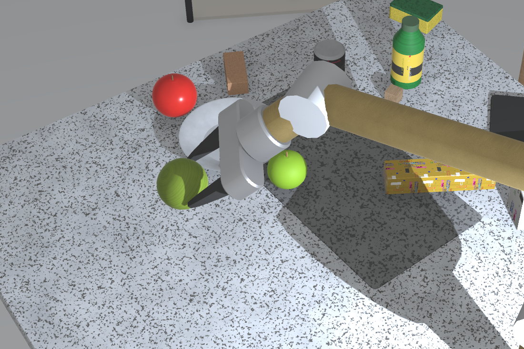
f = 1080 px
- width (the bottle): 0.06 metres
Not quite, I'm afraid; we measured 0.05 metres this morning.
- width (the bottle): 0.05 metres
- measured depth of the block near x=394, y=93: 1.7 metres
